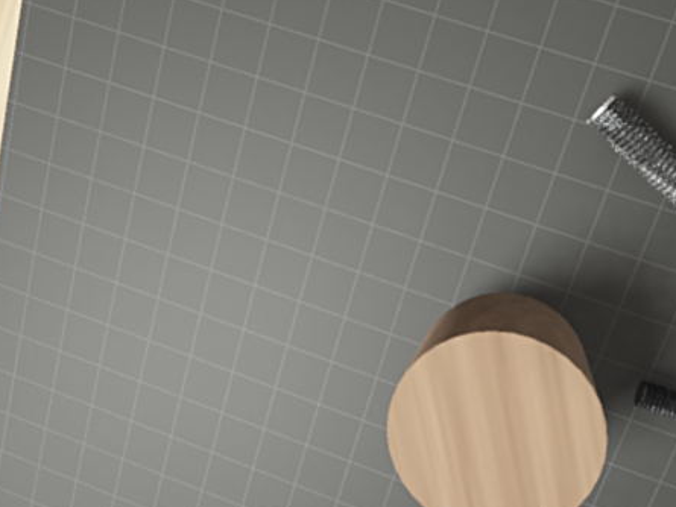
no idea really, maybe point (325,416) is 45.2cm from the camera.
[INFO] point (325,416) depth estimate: 19.9cm
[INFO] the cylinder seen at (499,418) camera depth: 13.8cm
